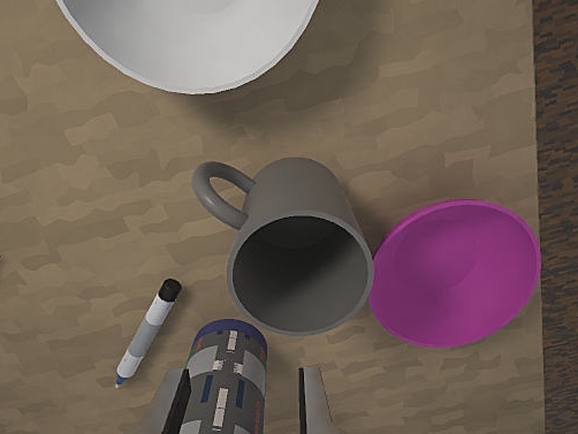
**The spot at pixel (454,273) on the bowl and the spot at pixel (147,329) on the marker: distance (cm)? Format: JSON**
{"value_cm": 25.6}

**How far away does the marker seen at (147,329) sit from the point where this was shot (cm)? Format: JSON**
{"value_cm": 31.3}

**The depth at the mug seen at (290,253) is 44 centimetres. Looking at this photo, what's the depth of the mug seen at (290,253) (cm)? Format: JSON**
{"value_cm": 44}

